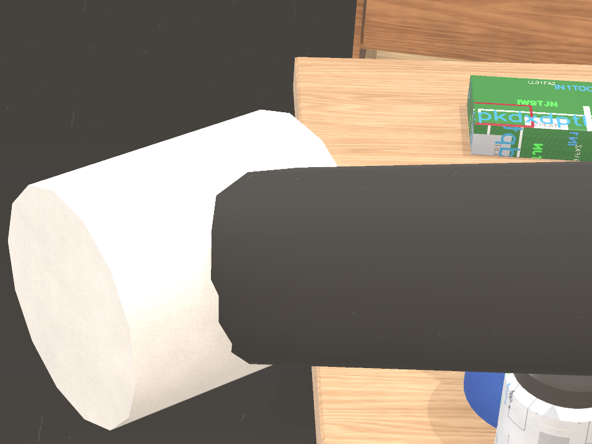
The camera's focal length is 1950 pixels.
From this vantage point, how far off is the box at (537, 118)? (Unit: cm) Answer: 137.3 cm
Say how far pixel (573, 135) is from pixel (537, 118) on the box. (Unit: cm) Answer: 2.8 cm
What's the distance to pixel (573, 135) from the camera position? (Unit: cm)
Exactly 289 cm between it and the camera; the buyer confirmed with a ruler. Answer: 289 cm
